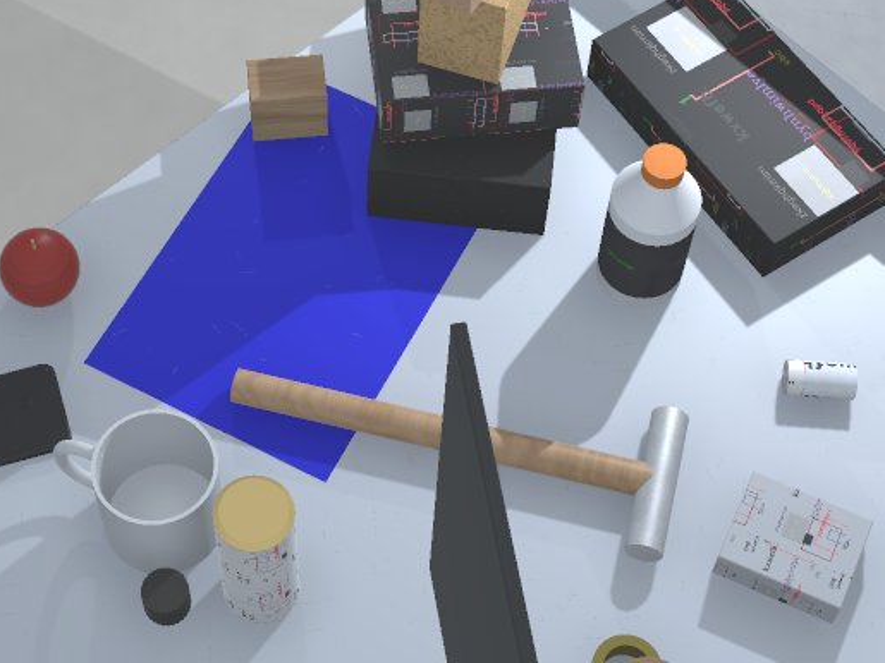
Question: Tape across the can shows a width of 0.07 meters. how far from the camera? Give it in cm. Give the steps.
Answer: True size = 7.0 cm (given)
Edge pixels: (217, 552), (296, 546)
Size in pixels = sqrt((296 - 217)**2 + (552 - 546)**2) = 79 px
Focal length ~ 1990 px
Distance from the camera = focal length * true size / size in pixels = 1990 * 7.0 / 79 = 176.3 cm
